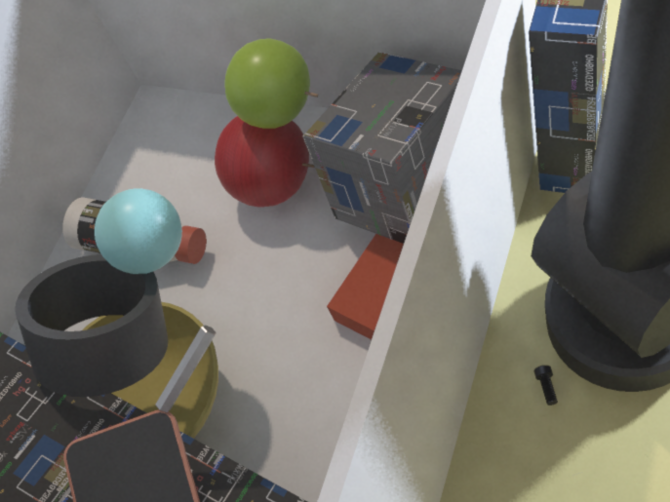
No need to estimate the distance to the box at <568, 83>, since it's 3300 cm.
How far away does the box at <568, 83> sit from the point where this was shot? I think there's been a mix-up: it looks like 59.7 cm, not 3300 cm.
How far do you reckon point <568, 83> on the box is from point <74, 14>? 42.7 cm
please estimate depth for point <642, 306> 52.6 cm
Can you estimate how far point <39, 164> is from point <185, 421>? 25.9 cm
